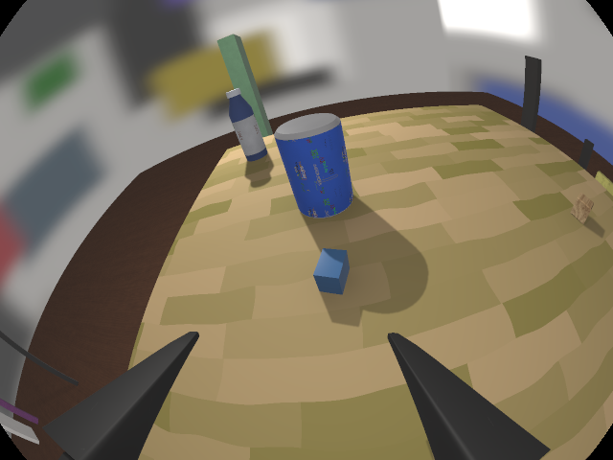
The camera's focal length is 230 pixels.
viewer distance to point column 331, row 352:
0.156m.
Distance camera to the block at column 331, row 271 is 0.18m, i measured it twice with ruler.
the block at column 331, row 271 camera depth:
0.18m.
